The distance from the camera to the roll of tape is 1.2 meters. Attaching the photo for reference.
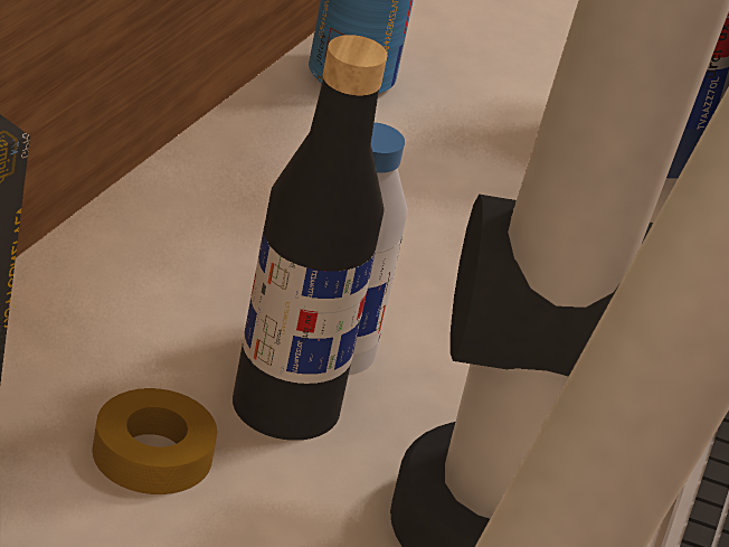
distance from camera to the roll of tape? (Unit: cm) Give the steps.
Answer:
Depth ≈ 120.0 cm, as given
So the depth is 120.0 cm.
